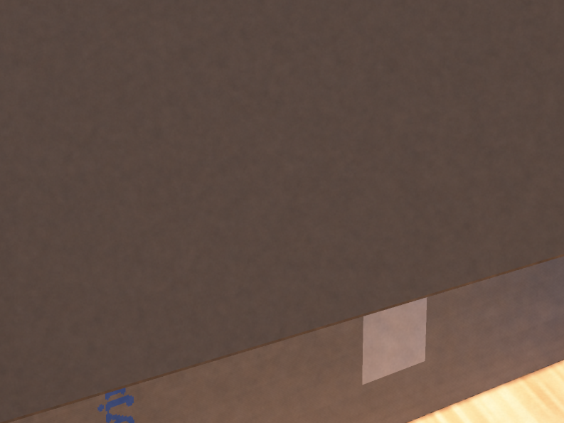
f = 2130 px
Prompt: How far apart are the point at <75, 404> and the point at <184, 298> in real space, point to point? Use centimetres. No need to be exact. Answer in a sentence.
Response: The distance is about 13 centimetres.

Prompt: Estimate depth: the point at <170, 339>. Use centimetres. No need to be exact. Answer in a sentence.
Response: I'd say 28 centimetres.

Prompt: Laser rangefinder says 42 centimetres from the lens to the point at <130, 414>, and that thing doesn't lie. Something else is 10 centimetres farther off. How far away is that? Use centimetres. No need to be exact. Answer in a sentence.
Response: That would be 52 centimetres.

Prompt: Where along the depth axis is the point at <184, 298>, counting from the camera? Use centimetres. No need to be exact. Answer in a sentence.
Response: The depth is 28 centimetres.

